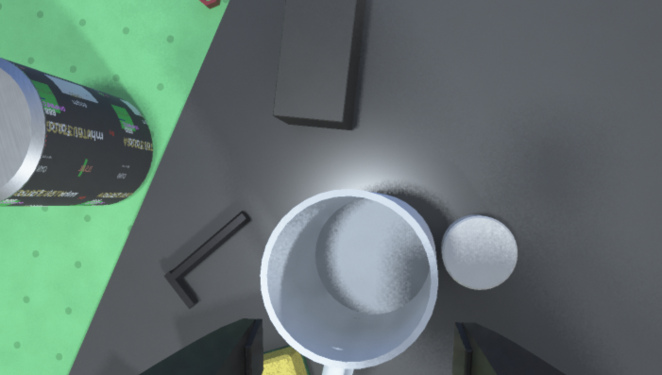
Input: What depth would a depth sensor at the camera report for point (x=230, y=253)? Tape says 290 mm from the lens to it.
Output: 290 mm.
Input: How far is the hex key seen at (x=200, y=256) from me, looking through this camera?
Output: 287 mm.
